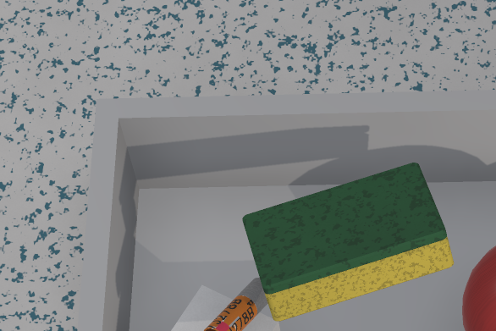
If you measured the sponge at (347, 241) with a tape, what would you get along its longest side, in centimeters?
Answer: 9.6 cm.
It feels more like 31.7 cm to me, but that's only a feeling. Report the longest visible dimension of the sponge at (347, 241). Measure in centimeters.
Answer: 9.6 cm.
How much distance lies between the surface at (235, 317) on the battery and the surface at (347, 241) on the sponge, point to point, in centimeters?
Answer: 6.9 cm.
